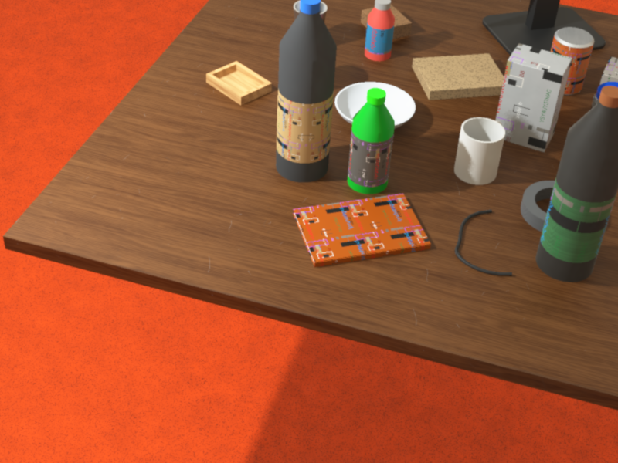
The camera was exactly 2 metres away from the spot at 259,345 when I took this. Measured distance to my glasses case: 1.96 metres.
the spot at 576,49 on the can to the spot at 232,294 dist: 0.66 metres
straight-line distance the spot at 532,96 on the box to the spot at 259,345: 0.88 metres
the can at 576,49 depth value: 1.45 metres
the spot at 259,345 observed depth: 2 metres
